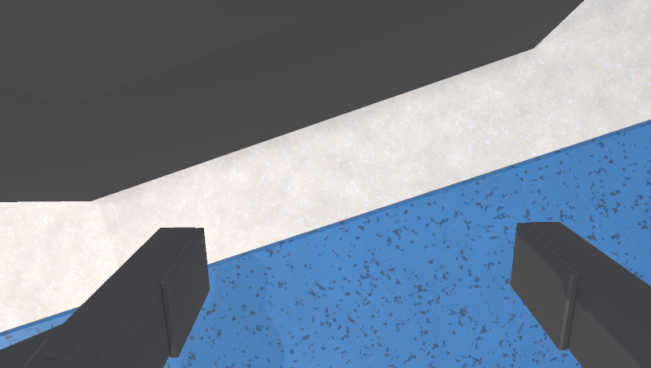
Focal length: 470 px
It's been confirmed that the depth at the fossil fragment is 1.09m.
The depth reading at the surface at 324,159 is 1.117m.
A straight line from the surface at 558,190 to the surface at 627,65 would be 0.992m long.
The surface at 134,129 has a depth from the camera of 0.718m.
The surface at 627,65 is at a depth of 1.05m.
